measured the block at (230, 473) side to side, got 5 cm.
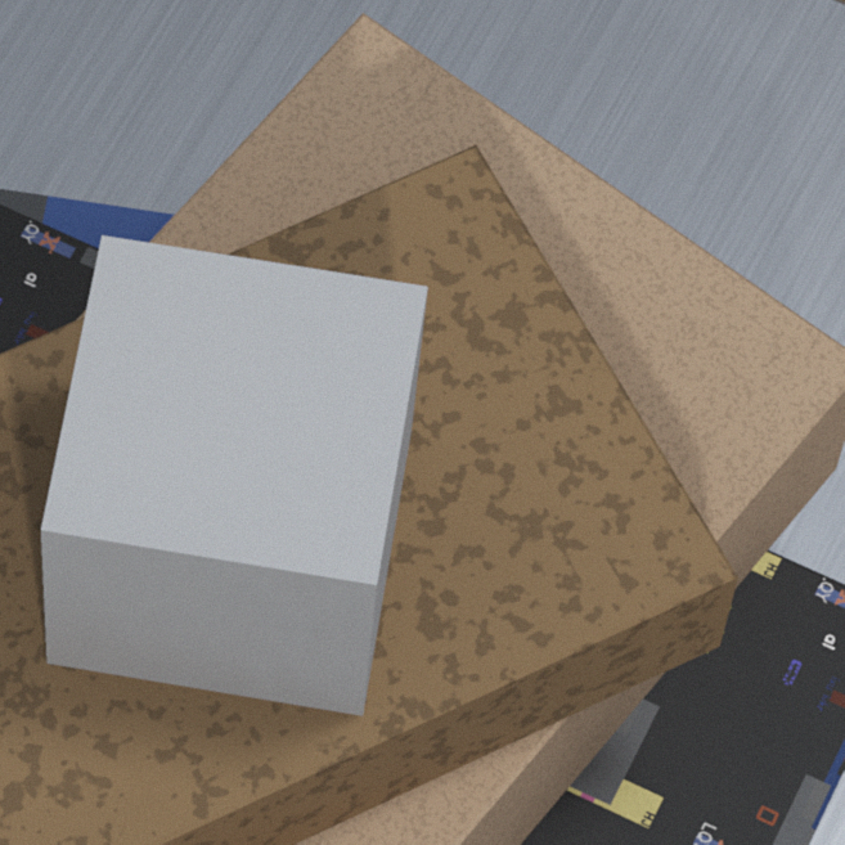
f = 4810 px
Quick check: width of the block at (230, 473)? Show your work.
Physical size ≈ 5.0 cm (from the question)
Answer: 5.0 cm
